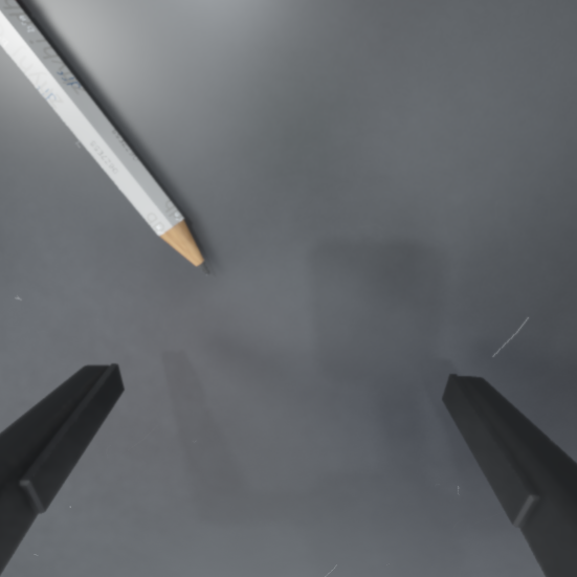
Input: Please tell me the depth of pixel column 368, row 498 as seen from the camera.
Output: Approximately 16.7 cm.
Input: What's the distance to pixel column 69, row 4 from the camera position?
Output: The depth is 7.8 cm.
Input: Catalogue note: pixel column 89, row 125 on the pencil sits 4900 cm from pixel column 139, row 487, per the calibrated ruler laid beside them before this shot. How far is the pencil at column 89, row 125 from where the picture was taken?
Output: It's roughly 8.1 cm from the lens.
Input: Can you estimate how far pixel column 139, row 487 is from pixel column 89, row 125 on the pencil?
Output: That 4900 cm doesn't fit this picture. I'd estimate 16.8 cm.
